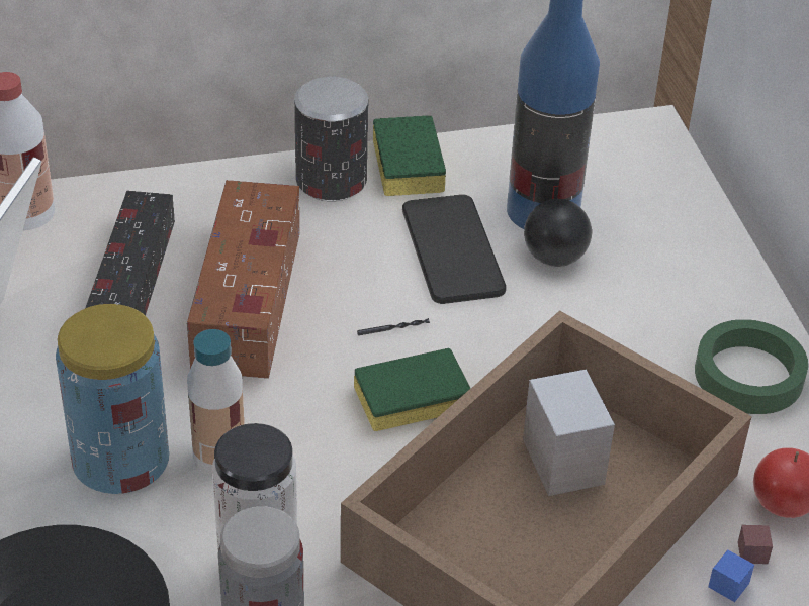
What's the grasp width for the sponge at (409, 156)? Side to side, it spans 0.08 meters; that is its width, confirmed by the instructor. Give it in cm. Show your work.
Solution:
Physical span ≈ 8.0 cm, as given
So the width is 8.0 cm.
